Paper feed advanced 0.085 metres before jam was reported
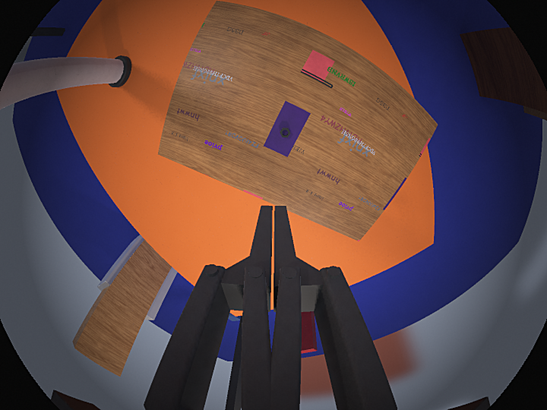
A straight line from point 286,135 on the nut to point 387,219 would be 0.361 metres long.
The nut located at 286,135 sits 0.358 metres from the camera.
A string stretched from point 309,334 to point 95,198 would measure 2.53 metres.
